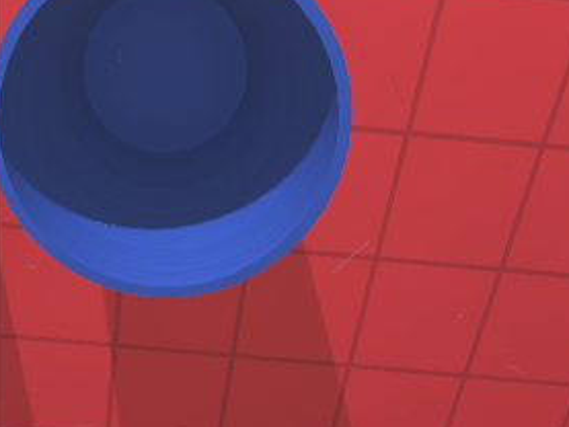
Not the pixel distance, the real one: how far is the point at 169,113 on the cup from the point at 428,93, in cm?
Approximately 8.7 cm

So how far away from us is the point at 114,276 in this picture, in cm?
Approximately 18.7 cm

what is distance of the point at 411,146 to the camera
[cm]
Approximately 27.7 cm

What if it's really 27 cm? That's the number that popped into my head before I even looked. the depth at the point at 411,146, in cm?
Approximately 27.7 cm

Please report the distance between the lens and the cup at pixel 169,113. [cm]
Approximately 25.5 cm

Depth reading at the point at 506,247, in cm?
Approximately 29.6 cm

